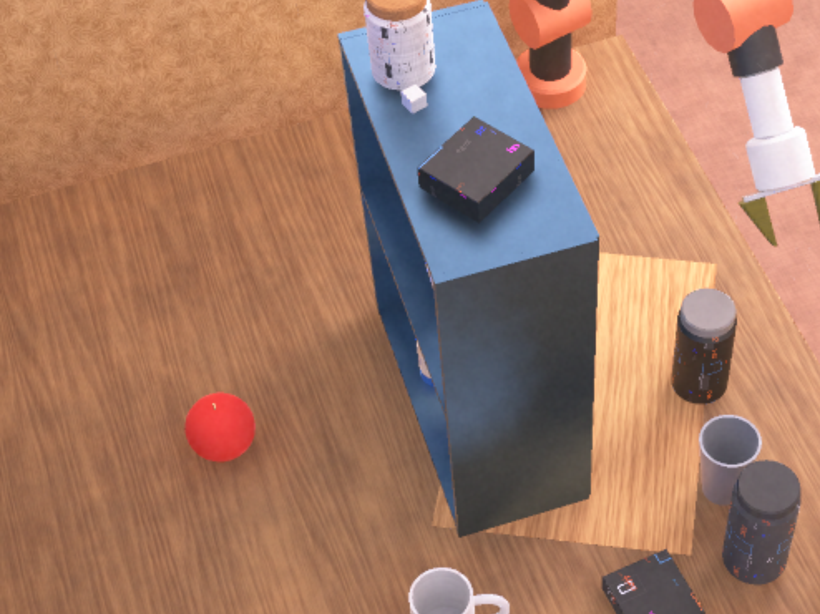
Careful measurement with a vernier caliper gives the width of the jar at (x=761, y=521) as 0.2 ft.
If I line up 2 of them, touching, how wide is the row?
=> 0.4 ft
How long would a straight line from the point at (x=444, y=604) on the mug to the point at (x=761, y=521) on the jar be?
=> 1 ft
